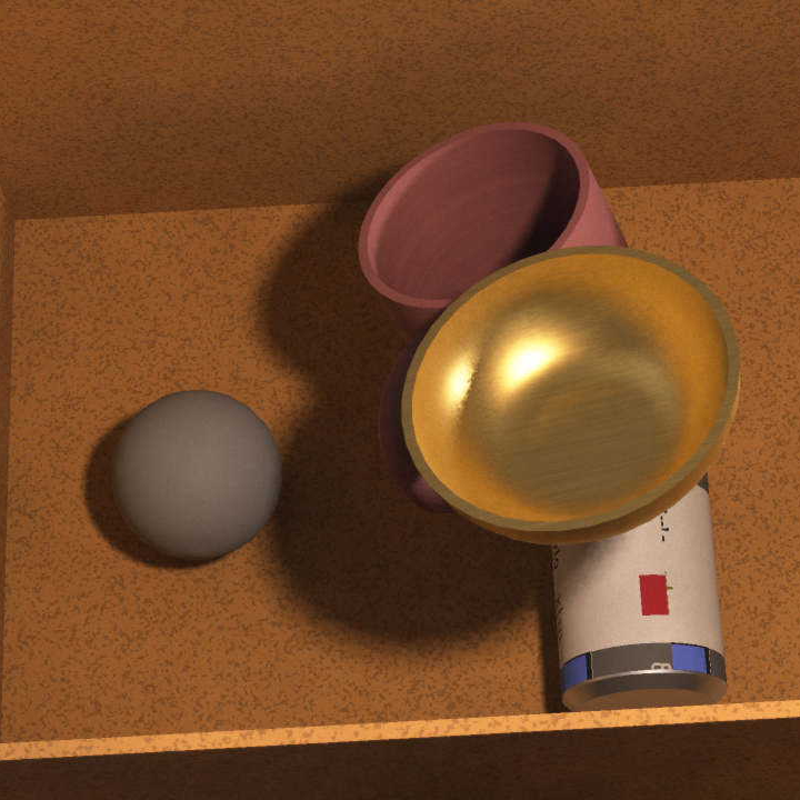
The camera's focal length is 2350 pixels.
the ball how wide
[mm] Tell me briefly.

Close to 55 mm.

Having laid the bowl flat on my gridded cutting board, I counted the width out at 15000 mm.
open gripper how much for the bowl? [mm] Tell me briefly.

Roughly 93 mm. The 15000 mm figure must have the wrong number or unit.

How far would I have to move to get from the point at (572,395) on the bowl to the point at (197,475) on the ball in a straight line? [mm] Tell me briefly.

151 mm or so.

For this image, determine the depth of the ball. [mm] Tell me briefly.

Depth: 759 mm.

